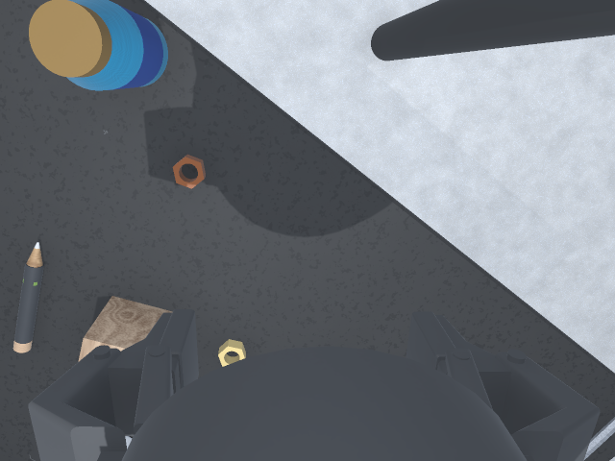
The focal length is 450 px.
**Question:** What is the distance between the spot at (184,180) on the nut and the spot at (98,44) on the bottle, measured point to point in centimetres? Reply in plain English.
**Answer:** A straight line from the spot at (184,180) on the nut to the spot at (98,44) on the bottle would be 12.6 cm long.

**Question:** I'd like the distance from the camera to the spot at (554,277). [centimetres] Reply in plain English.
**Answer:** The spot at (554,277) sits 142.8 cm from the camera.

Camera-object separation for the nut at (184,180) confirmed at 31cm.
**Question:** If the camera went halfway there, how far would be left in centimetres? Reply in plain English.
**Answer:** That would be 15.5 cm.

